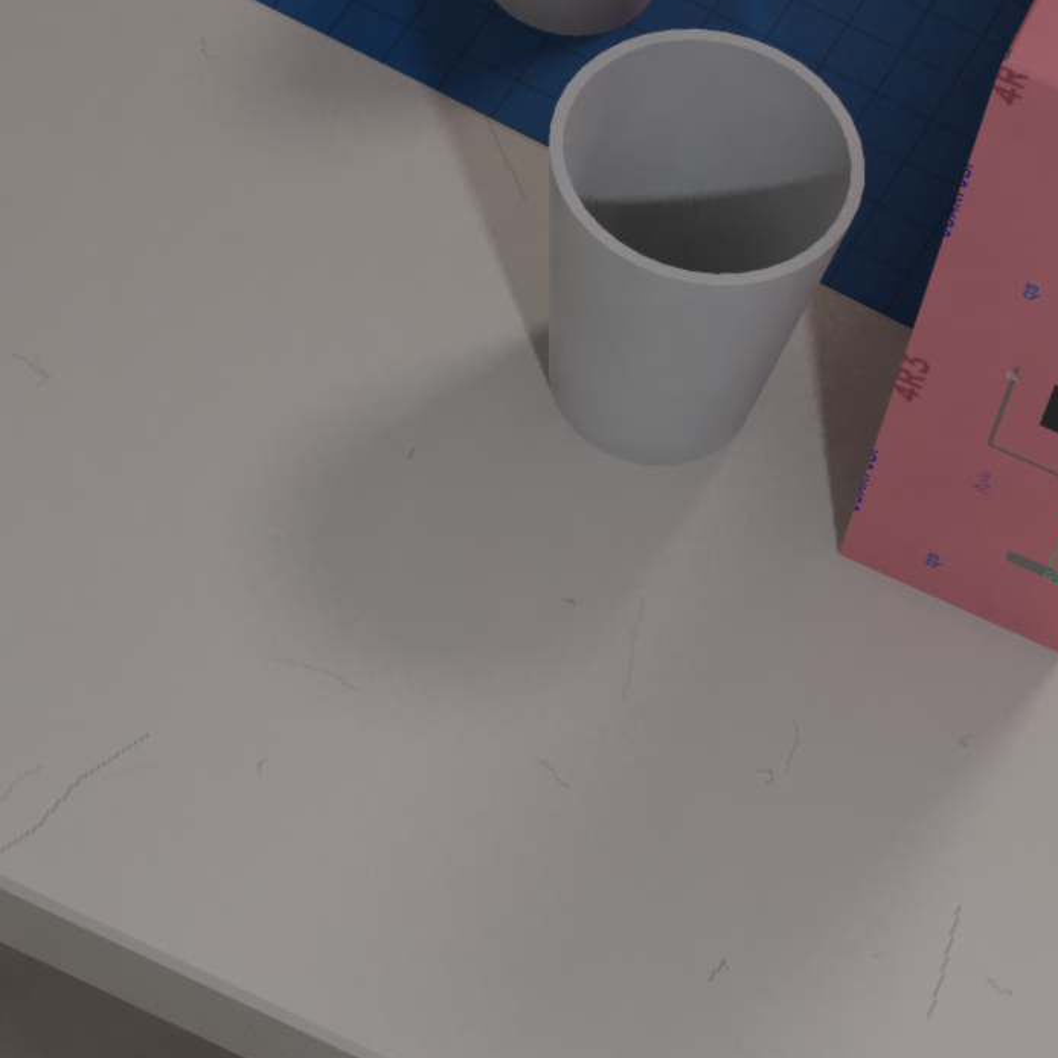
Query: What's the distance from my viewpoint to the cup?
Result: 102.9 centimeters.
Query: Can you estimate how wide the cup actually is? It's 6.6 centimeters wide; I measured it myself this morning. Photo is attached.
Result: 6.6 centimeters.
